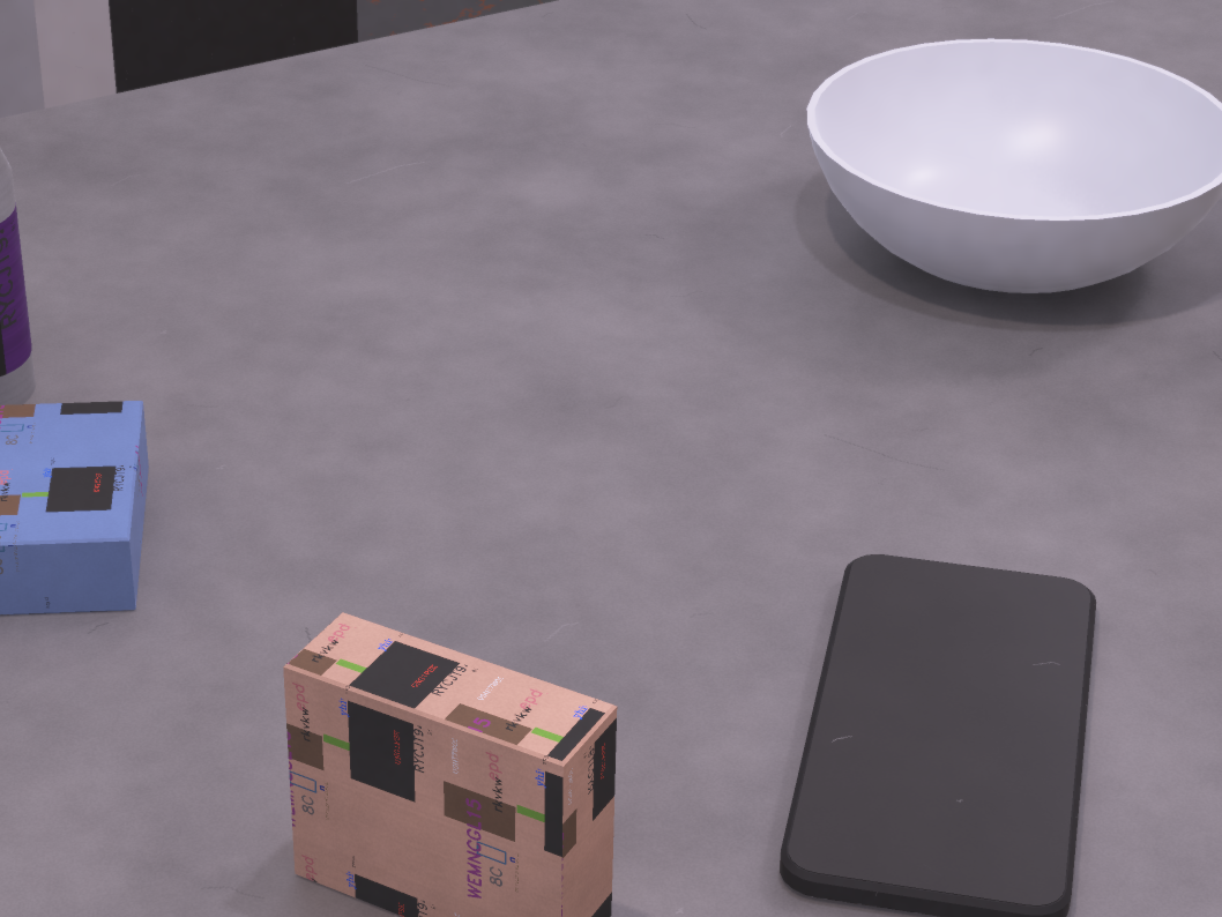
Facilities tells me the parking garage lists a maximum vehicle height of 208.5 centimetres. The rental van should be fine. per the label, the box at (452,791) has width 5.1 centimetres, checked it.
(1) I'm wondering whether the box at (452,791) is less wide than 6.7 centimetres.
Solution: Yes
